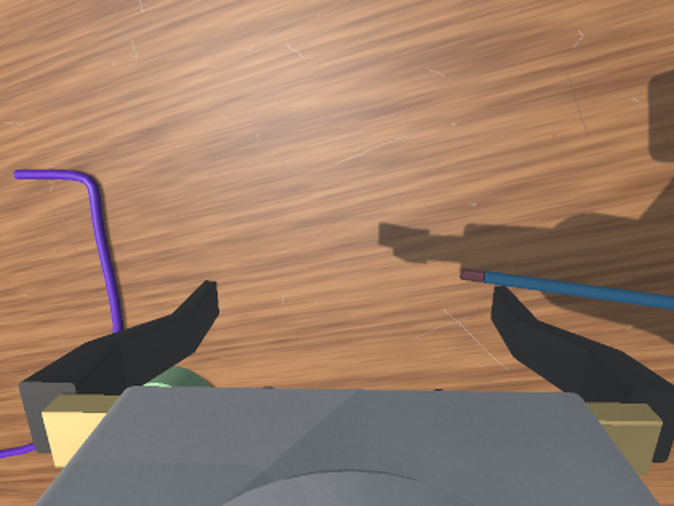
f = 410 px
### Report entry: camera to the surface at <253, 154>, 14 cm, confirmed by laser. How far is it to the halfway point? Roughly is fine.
That would be 7 cm.

